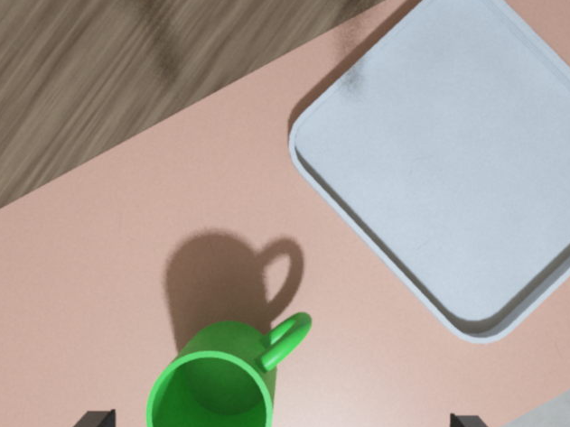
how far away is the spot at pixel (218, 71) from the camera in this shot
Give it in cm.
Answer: About 33.5 cm
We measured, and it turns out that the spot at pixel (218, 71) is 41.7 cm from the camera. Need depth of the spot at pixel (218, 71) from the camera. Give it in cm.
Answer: 41.7 cm
